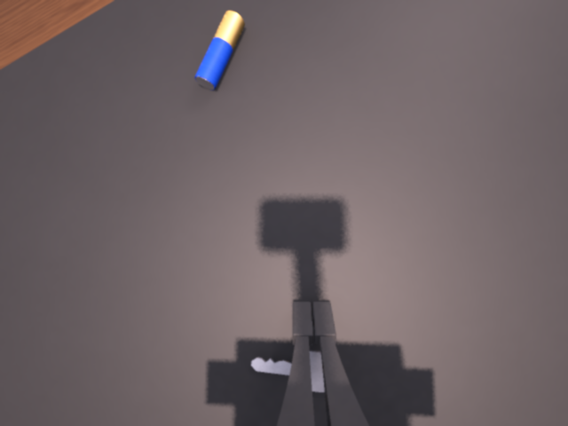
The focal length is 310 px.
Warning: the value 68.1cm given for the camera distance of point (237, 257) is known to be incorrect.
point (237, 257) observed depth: 18.6cm
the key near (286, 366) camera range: 17.1cm
